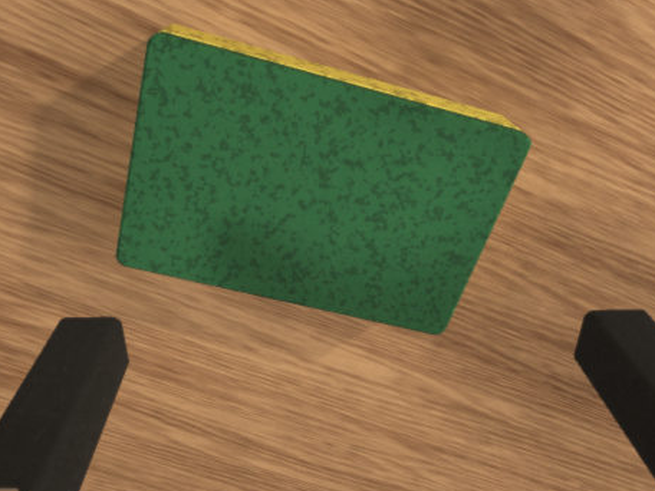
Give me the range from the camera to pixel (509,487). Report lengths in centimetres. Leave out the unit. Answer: 28
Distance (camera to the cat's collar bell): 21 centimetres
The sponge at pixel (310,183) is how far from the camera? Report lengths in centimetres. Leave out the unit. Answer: 18
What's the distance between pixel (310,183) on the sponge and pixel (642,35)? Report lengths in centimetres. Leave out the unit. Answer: 11
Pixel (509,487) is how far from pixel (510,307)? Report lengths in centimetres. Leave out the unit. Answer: 10
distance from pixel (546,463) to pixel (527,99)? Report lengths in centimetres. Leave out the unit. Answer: 17
